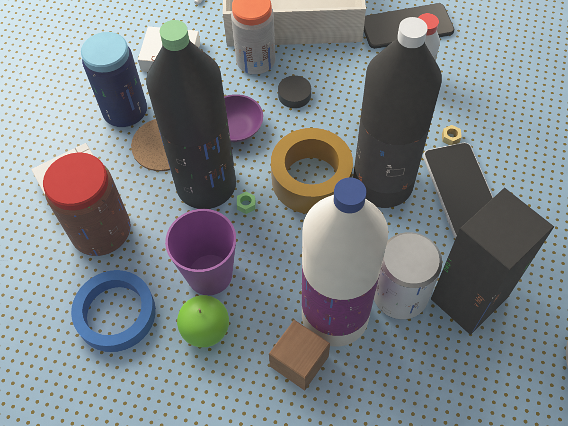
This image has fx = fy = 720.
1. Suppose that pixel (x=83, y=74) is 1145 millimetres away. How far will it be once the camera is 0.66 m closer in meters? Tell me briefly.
That would be 0.485 m.
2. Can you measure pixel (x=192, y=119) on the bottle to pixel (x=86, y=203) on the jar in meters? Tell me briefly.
I get 0.169 m.
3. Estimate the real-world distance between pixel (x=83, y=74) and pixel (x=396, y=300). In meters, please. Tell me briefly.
I get 0.625 m.
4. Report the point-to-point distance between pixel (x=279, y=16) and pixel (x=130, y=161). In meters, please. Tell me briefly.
I get 0.323 m.
